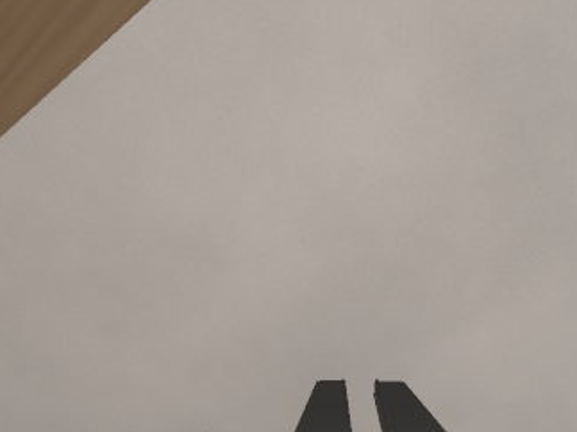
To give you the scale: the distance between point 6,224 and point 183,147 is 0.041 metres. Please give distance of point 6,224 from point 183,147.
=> According to the information above, 0.041 metres.
